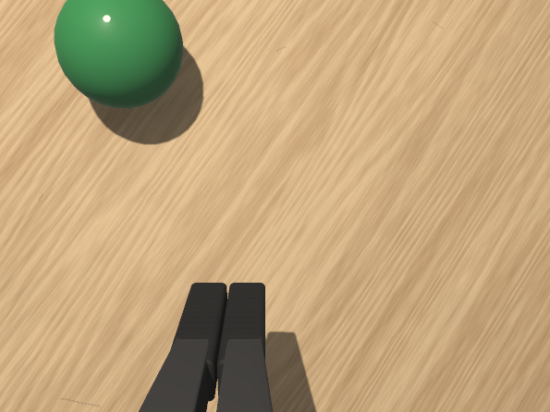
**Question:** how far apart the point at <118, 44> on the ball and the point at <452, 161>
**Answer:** approximately 126 millimeters

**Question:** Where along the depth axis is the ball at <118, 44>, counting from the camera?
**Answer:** approximately 142 millimeters

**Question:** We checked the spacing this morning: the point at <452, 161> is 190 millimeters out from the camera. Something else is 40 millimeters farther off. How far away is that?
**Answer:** 230 millimeters

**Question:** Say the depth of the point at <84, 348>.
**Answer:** approximately 171 millimeters

